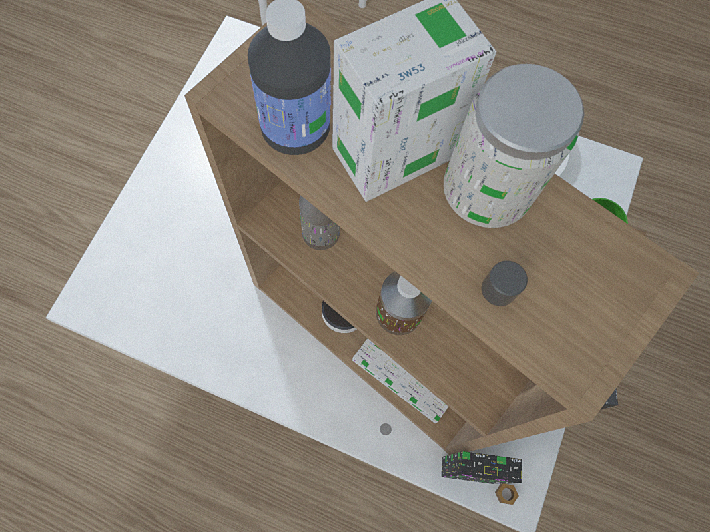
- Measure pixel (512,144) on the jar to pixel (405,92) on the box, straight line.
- 8.6 centimeters or so.
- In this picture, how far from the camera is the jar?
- 44.1 centimeters from the camera.
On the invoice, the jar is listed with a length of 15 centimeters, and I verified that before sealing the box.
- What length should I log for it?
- 15 centimeters.
